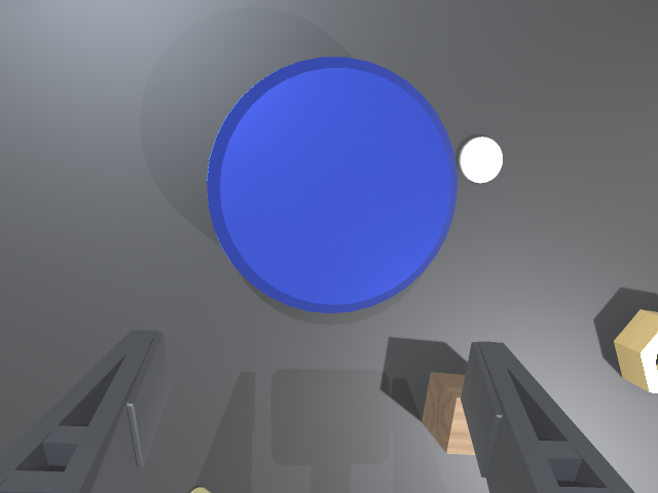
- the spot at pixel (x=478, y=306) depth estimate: 24.6 centimeters.
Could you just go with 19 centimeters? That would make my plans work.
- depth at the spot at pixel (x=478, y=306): 24.6 centimeters.
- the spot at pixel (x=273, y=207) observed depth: 18.8 centimeters.
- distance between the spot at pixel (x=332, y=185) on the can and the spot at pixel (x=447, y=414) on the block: 10.1 centimeters.
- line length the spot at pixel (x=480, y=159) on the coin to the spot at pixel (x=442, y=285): 5.3 centimeters.
